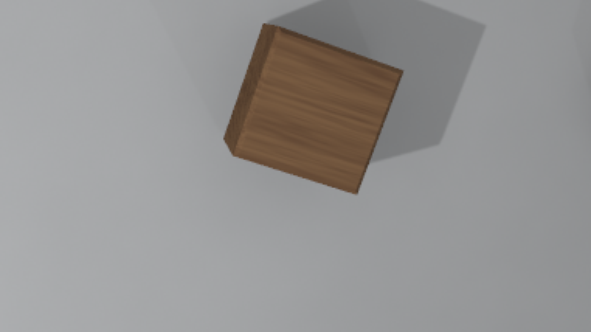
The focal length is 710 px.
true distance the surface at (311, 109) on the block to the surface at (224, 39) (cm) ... 3.9
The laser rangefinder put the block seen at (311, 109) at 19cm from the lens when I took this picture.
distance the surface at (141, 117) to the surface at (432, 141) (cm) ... 9.2
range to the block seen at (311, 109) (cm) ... 19
